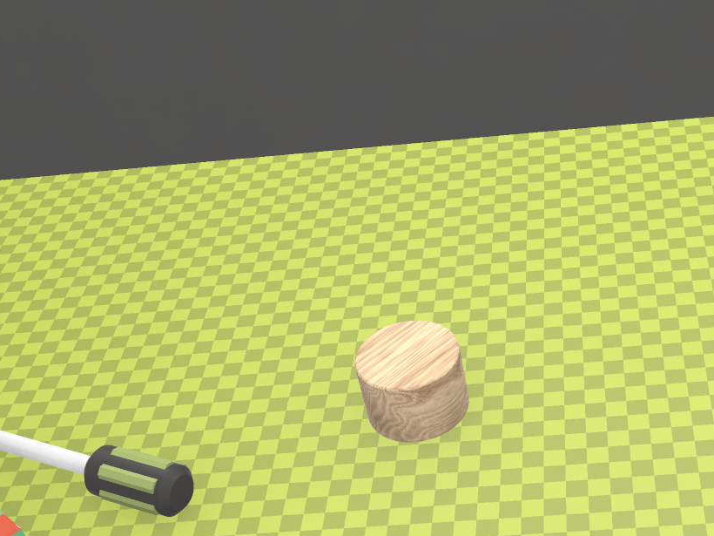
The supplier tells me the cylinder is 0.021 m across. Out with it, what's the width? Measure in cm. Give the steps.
True span ≈ 2.1 cm (as stated)
Answer: 2.1 cm
